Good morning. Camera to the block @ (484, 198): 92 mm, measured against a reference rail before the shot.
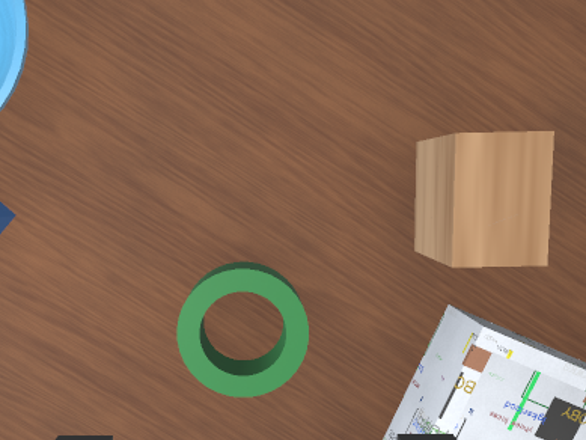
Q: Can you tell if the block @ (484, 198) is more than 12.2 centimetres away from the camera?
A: nope
